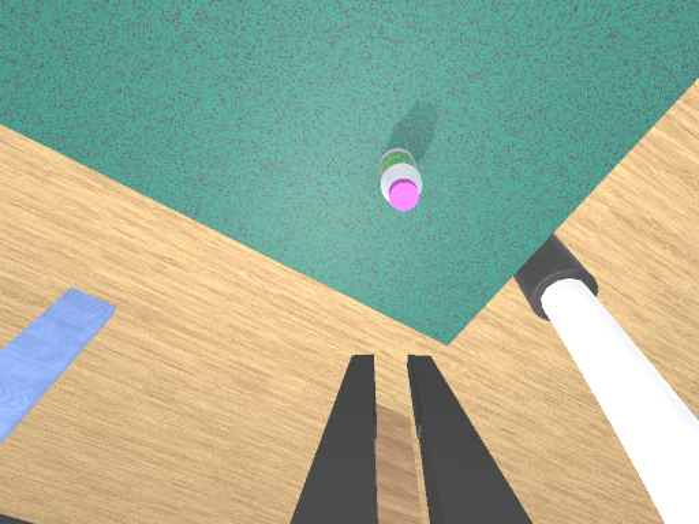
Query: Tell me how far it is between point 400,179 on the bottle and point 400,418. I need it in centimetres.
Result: Estimated: 181.4 cm.
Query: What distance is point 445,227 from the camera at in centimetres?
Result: 54.7 cm or so.
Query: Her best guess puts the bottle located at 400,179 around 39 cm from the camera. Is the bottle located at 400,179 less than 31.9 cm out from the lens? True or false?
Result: False.
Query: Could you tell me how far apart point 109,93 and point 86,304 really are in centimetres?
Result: About 150.1 cm apart.
